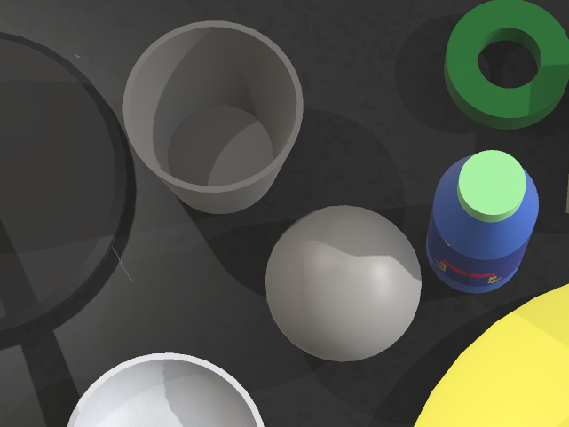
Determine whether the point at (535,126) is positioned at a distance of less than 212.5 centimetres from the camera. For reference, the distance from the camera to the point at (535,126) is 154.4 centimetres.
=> Yes
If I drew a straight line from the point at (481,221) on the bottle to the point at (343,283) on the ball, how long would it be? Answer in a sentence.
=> I get 9.8 centimetres.
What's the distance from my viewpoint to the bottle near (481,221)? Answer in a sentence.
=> That's 138.5 centimetres.
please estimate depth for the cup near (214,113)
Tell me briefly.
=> 154.4 centimetres from the camera.
